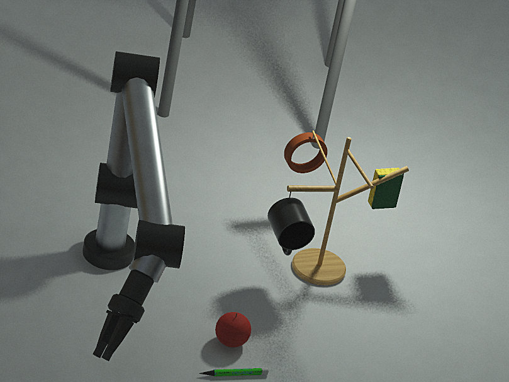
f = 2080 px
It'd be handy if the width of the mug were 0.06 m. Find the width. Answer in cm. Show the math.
Distance ≈ 443.4 cm
Endpoints: (274, 232), (308, 216)
Apparent size = √((308 - 274)² + (232 - 216)²) = 38 px
Real size = distance · apparent size / focal length = 443.4 · 38 / 2080 = 8.1 cm
